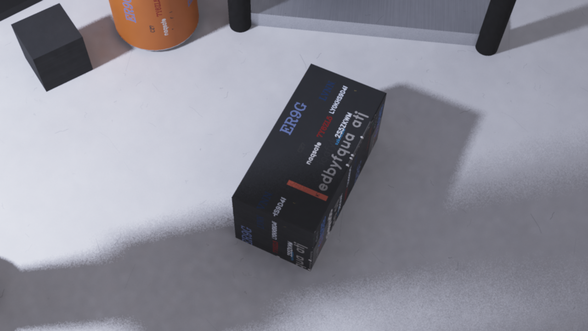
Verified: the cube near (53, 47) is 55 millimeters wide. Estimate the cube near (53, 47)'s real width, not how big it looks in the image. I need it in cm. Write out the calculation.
Real size = 5.5 cm (your figure)
Answer: 5.5 cm
